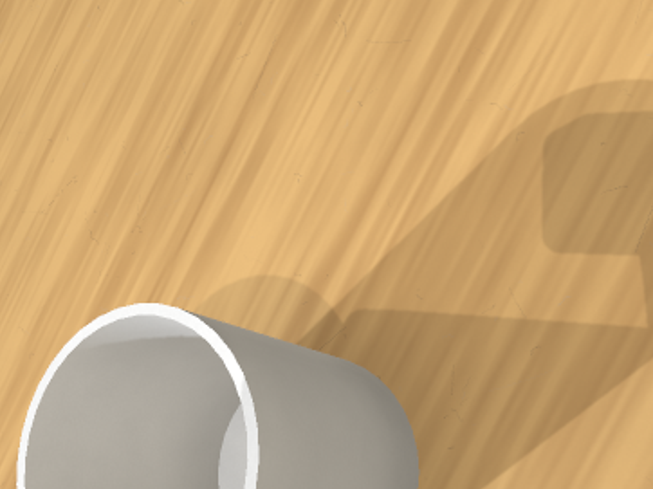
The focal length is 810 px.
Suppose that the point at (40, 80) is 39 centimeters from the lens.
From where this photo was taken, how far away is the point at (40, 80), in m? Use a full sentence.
The distance between the lens and the point at (40, 80) is 0.39 m.
